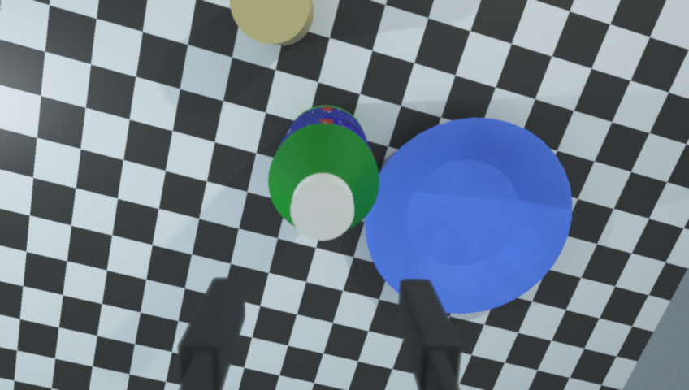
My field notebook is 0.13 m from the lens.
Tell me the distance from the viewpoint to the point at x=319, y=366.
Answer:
0.432 m
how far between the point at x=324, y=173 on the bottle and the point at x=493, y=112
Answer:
0.197 m
